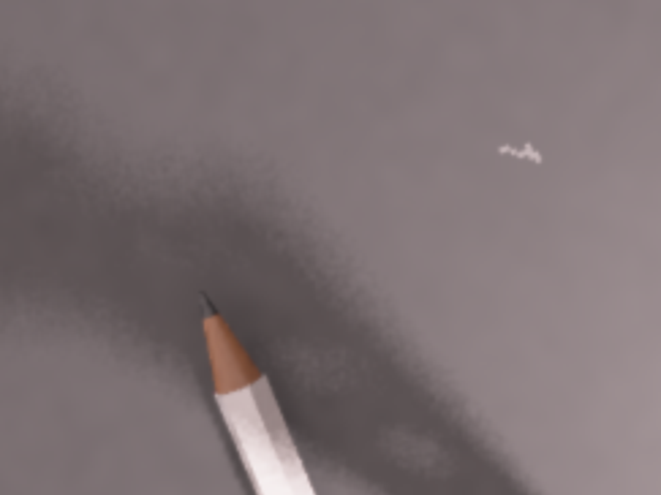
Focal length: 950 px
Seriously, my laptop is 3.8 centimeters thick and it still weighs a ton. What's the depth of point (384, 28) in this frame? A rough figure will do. 13 centimeters
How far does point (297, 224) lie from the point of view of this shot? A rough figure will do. 13 centimeters
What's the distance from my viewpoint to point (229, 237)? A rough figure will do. 13 centimeters
